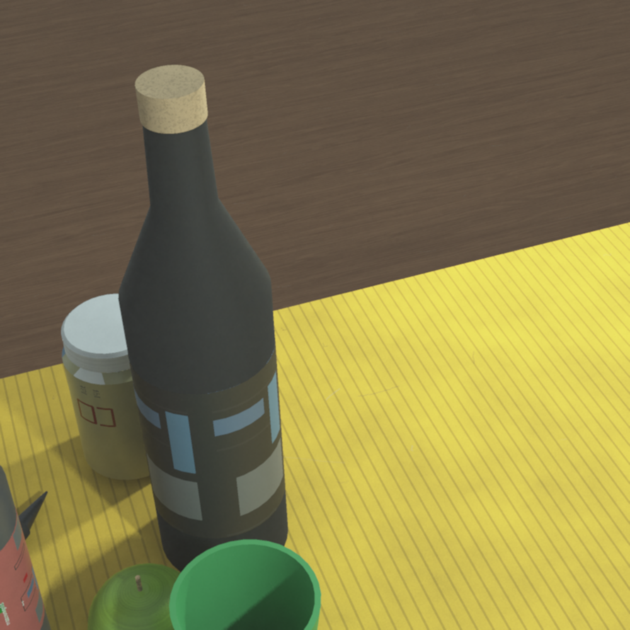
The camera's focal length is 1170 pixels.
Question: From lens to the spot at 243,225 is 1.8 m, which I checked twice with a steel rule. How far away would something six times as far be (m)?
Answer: Going by the figure you gave, it's 10.8 m.

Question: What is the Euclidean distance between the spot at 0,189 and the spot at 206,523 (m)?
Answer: I get 1.444 m.

